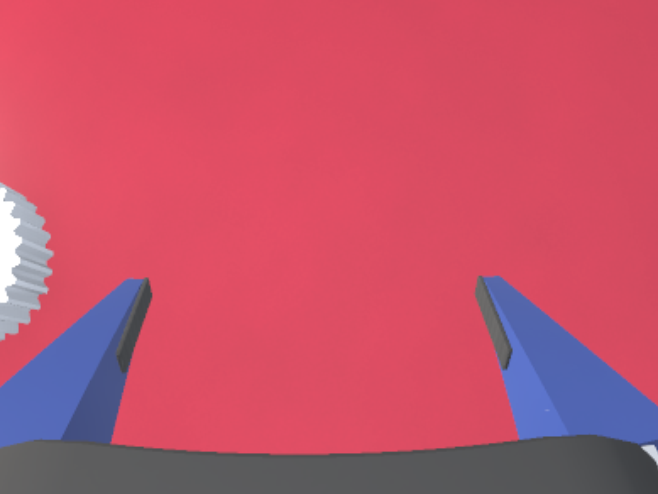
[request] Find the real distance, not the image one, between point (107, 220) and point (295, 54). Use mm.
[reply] 66 millimeters
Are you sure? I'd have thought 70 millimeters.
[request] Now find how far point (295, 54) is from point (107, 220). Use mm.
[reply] 66 millimeters
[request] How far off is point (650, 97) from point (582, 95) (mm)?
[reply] 22 millimeters
